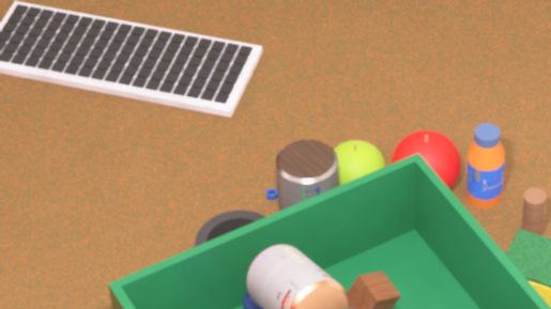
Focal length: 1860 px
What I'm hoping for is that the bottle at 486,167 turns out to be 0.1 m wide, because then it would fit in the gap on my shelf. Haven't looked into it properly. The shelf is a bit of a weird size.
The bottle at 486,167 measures 0.04 m across.
